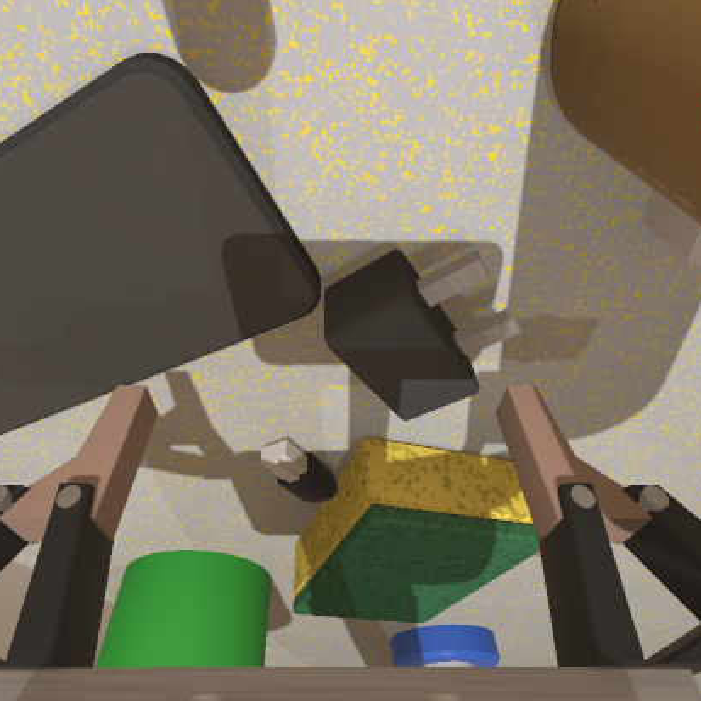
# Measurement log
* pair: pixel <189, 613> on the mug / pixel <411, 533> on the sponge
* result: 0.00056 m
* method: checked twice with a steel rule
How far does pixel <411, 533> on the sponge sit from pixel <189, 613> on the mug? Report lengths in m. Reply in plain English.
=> 0.00056 m can't be right. It looks like about 0.143 m.
